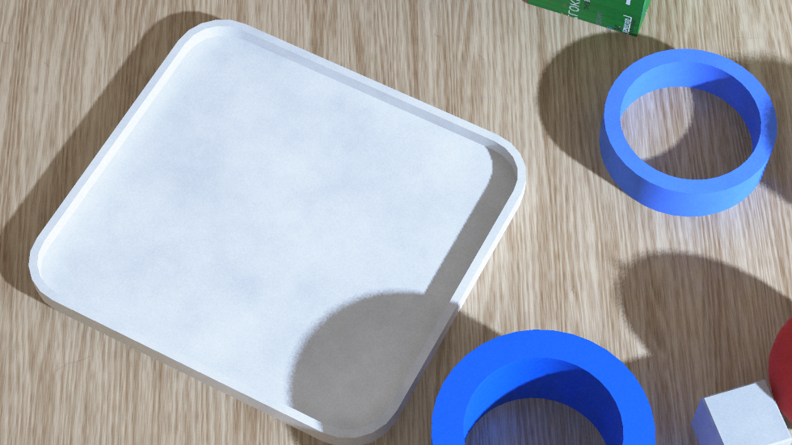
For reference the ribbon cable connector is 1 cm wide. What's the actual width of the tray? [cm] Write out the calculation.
Distance ~ 88.6 cm
Opposite edges: (107, 139), (458, 311)
Apparent span = sqrt((458 - 107)**2 + (311 - 139)**2) = 391 px
Focal length ~ 1680 px
Physical span = distance * apparent span / focal length = 88.6 * 391 / 1680 = 20.6 cm
